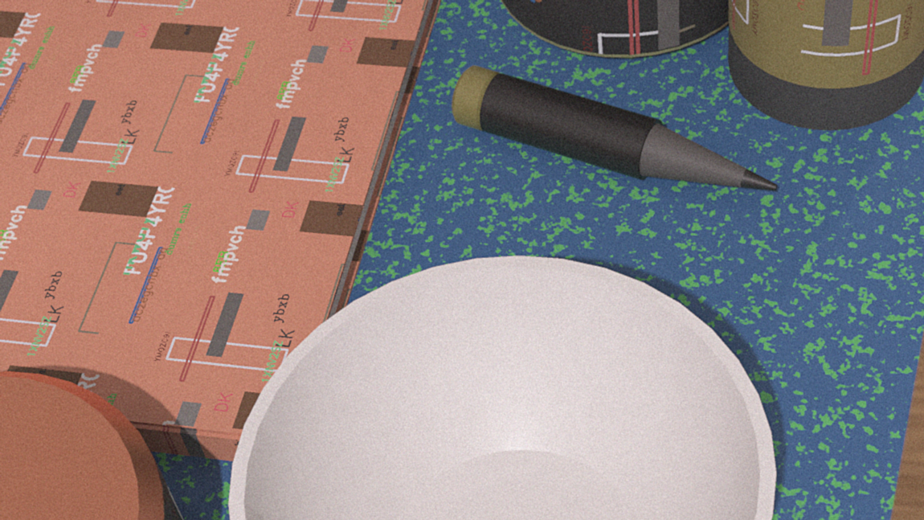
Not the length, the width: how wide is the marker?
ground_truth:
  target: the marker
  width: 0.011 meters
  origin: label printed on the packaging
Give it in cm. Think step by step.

True span = 1.1 cm (given)
Answer: 1.1 cm
